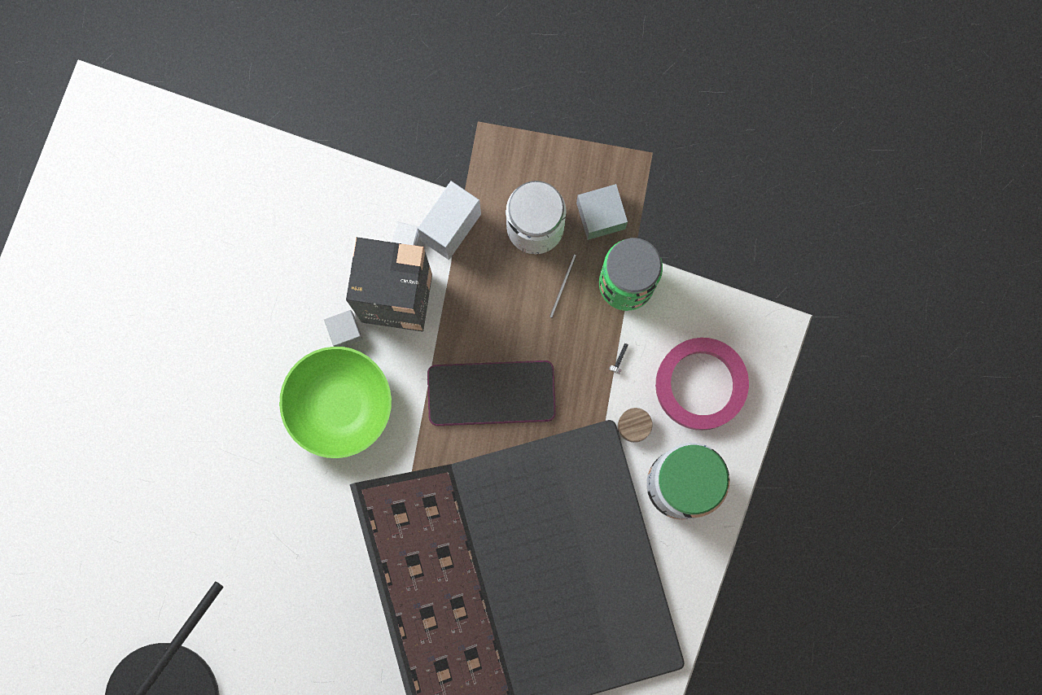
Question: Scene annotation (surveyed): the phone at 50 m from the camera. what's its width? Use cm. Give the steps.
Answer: 50 m can't be right, so I'll go by the picture.
Distance ≈ 202.9 cm
Edge pixels: (490, 362), (492, 423)
Size in pixels = sqrt((492 - 490)^2 + (423 - 362)^2) = 61 px
Focal length ≈ 1710 px
Real size = distance * size in pixels / focal length = 202.9 * 61 / 1710 = 7.2 cm
